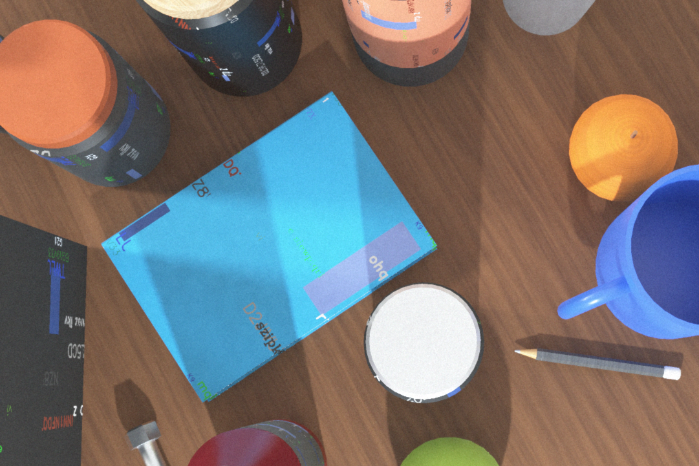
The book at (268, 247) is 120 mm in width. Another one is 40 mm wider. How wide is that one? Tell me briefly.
That would be 160 mm.
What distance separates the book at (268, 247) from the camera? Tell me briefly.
624 mm.
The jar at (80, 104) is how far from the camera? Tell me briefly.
535 mm.
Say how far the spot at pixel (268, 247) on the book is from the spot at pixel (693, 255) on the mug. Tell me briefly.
It comes to 267 mm.
